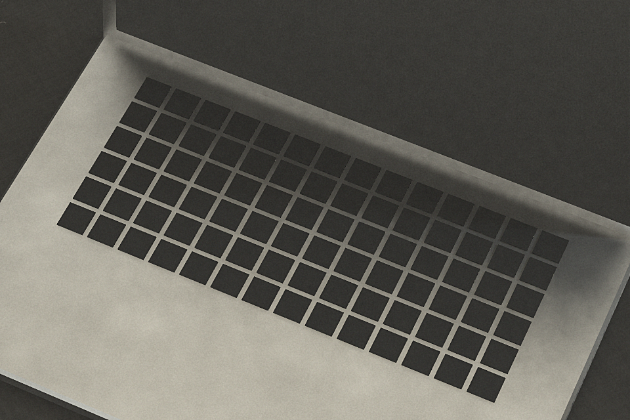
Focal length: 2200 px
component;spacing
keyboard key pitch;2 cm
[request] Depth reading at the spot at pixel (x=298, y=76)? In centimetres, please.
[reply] I'd say 124.7 cm.
